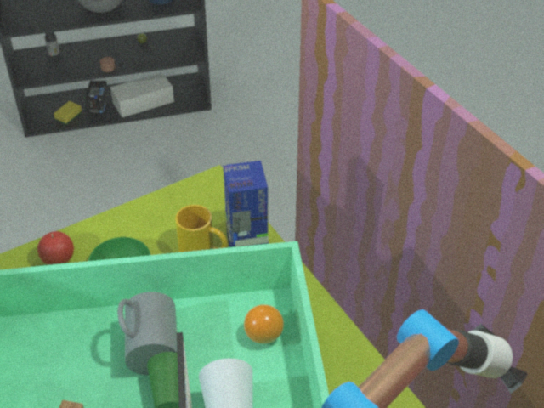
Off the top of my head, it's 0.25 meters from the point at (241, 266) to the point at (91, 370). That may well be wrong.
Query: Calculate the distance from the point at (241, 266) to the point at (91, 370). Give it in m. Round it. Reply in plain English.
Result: The segment joining the point at (241, 266) and the point at (91, 370) has a length of 0.33 meters.
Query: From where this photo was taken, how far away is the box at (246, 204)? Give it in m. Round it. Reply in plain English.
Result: The box at (246, 204) is at a depth of 1.62 meters.
